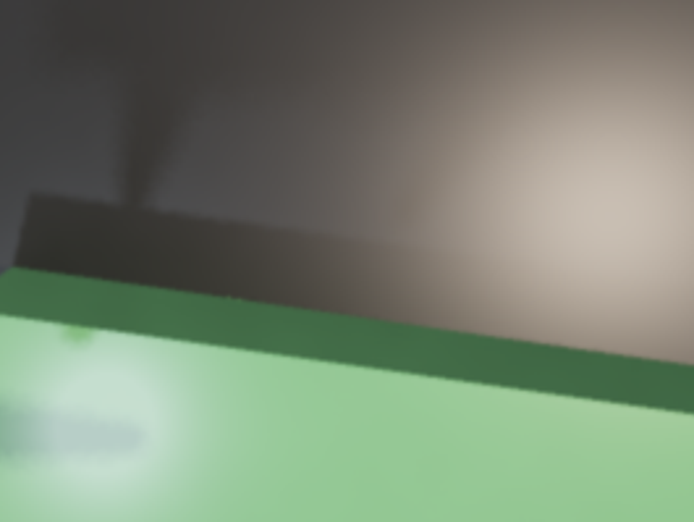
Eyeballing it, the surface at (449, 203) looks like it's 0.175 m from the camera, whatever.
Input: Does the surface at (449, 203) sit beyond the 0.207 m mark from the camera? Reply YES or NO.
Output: YES
